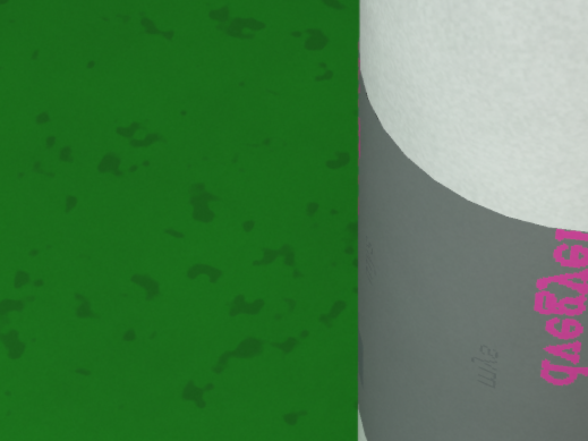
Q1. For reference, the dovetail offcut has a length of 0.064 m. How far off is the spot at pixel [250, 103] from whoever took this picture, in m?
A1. The depth is 0.454 m.

